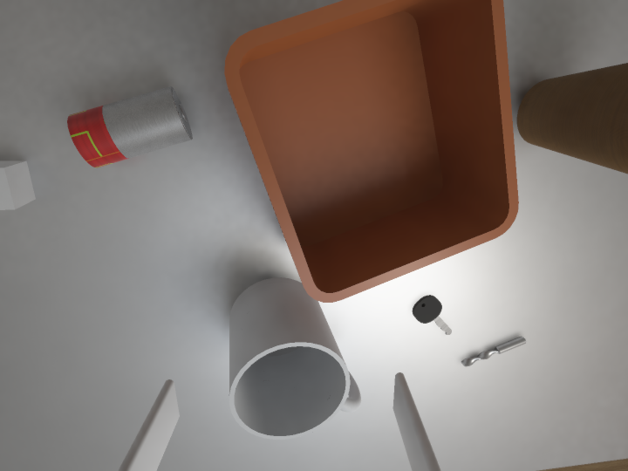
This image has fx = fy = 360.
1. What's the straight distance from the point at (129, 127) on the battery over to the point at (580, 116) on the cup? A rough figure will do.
Roughly 28 cm in a straight line.
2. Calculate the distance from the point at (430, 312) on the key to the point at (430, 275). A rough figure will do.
About 4 cm apart.
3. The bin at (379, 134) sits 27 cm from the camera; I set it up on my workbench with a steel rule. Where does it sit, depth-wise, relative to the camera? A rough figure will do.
27 cm.
